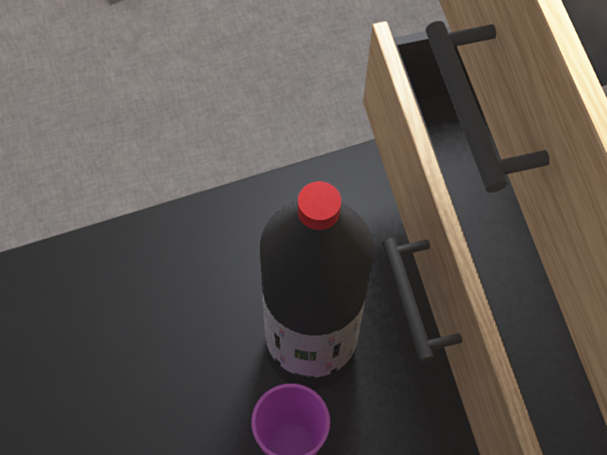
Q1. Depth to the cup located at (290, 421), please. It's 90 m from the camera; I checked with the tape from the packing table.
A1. I think there's been a mix-up: it looks like 90.3 cm, not 90 m.

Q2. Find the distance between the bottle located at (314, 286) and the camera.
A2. 71.2 cm

